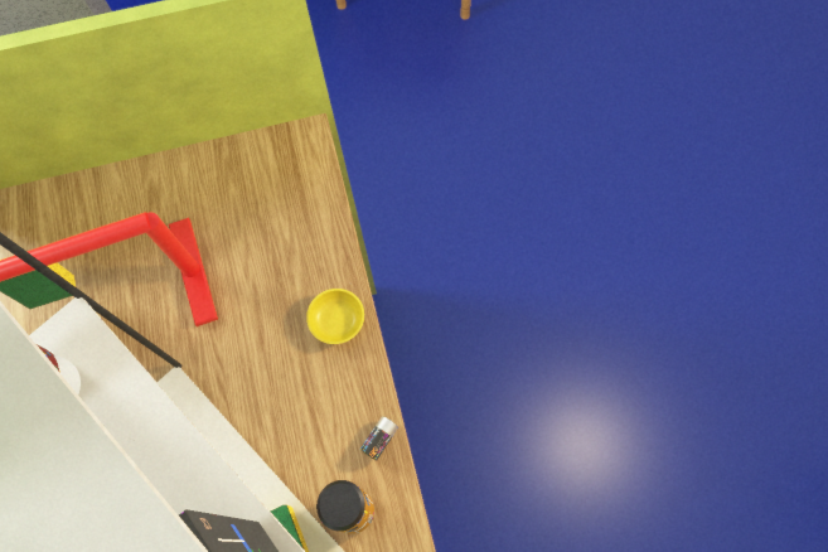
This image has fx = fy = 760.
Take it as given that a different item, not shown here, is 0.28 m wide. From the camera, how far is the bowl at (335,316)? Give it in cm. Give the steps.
True size ≈ 7.7 cm
Opposite edges: (306, 316), (363, 316)
Apparent size = 363 - 306 = 57 px
Distance from the camera = focal length × true size / apparent size = 760 × 7.7 / 57 = 102.7 cm
